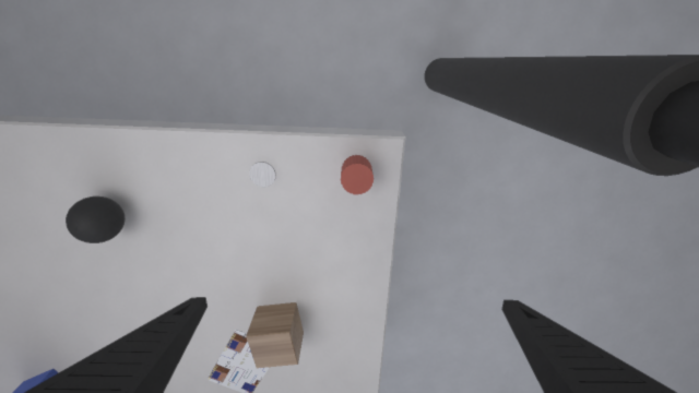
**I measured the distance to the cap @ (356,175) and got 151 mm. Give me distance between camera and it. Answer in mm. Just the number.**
151

